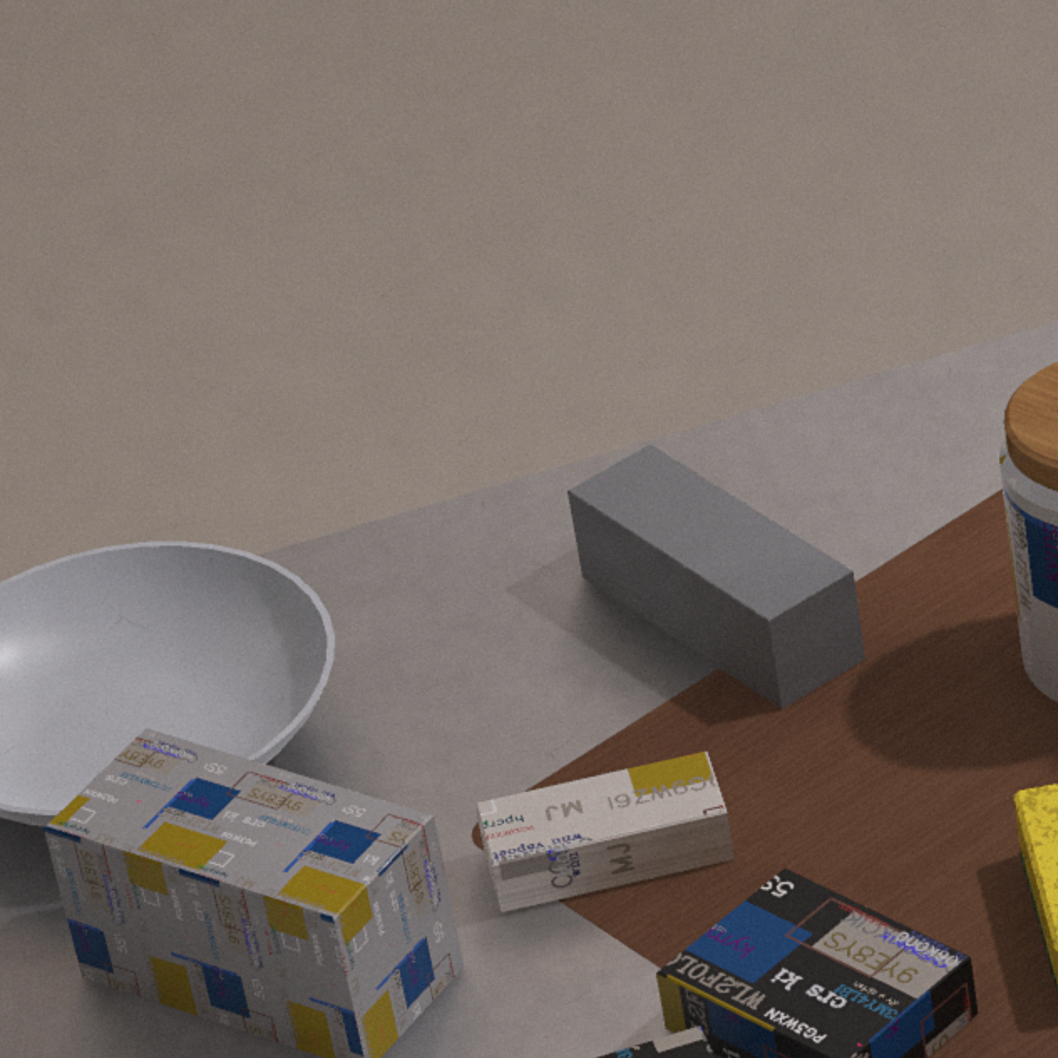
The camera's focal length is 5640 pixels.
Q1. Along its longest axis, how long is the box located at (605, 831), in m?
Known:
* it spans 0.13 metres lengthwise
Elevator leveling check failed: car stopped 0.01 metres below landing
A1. 0.13 metres

